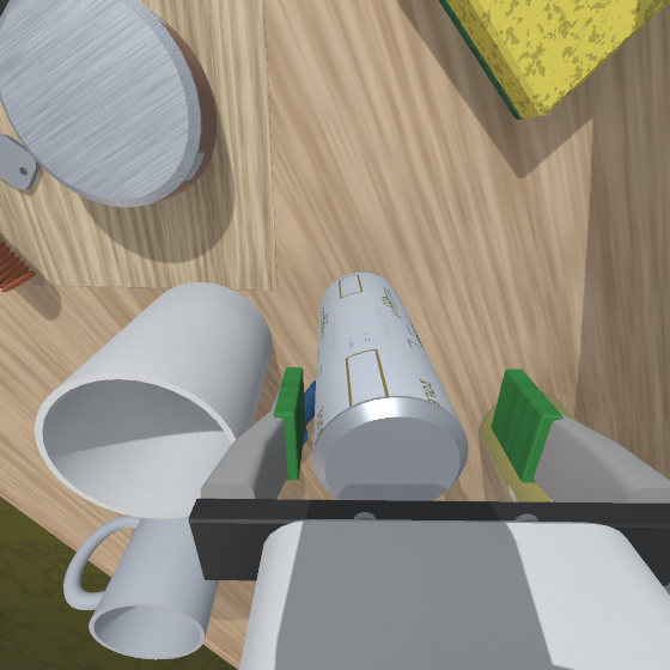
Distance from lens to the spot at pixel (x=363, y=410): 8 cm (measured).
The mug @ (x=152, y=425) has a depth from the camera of 16 cm.
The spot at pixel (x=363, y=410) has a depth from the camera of 8 cm.
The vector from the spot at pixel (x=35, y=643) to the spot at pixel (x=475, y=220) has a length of 180 cm.
